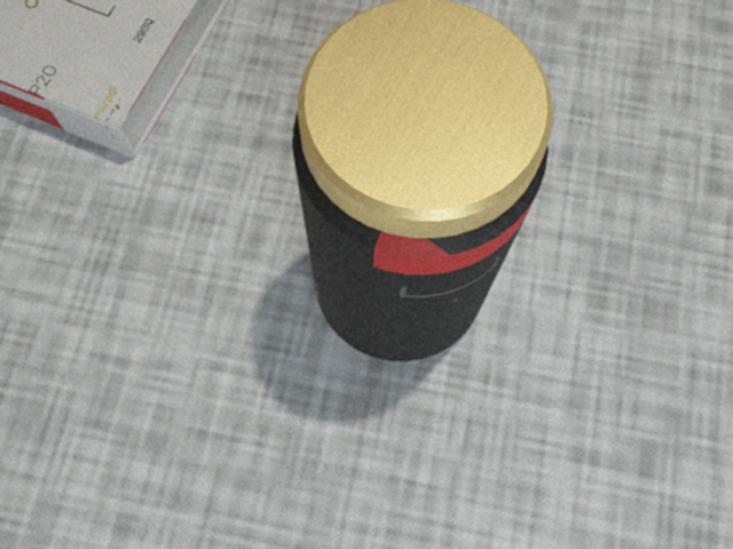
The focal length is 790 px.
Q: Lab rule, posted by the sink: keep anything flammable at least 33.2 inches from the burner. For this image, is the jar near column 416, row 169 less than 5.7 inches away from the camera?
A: no
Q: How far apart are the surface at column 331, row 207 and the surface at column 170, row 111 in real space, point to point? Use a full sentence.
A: The segment joining the surface at column 331, row 207 and the surface at column 170, row 111 has a length of 7.2 inches.
